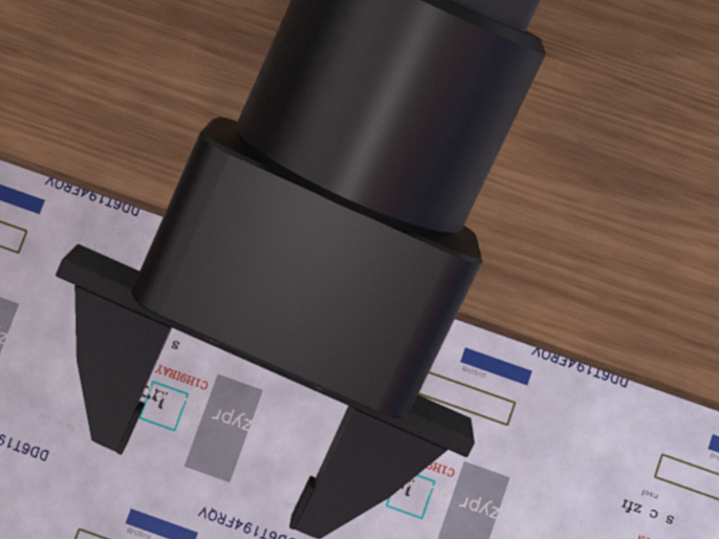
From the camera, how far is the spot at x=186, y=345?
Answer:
1.643m
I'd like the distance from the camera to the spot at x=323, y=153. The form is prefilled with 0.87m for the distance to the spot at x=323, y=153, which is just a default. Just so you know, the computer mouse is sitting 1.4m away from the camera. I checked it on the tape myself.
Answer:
0.411m
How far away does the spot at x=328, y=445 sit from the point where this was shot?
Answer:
1.631m
